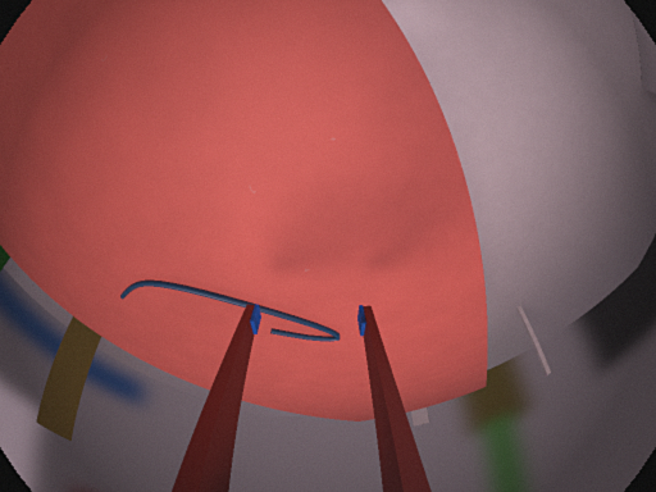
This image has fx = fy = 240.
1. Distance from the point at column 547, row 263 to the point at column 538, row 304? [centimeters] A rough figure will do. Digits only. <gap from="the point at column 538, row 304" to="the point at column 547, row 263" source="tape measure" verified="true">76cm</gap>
76
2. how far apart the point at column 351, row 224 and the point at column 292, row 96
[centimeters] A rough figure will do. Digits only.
9
